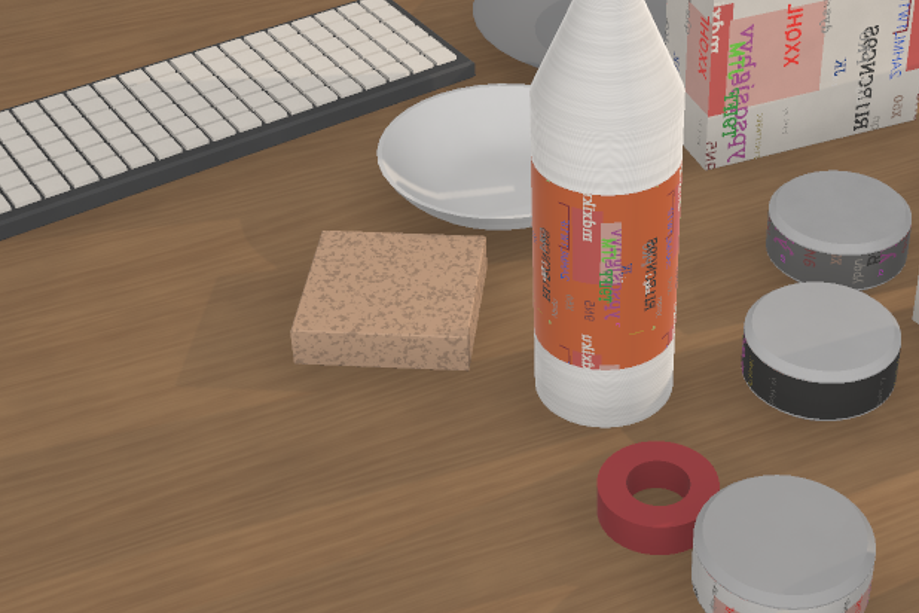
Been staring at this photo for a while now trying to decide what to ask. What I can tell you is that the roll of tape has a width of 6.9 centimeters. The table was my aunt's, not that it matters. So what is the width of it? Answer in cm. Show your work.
Physical size ≈ 6.9 cm (your figure)
Answer: 6.9 cm
